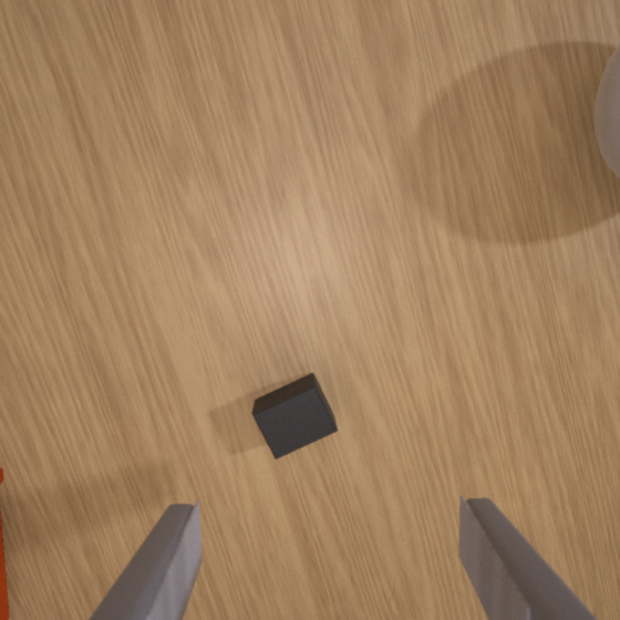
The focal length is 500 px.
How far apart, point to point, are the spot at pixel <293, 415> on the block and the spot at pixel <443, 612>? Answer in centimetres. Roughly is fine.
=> 11 cm
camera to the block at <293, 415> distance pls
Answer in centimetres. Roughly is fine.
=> 18 cm
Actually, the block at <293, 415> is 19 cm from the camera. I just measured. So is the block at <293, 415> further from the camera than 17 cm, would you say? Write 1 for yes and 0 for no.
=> 1
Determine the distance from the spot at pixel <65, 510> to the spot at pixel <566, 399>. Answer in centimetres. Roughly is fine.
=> 22 cm
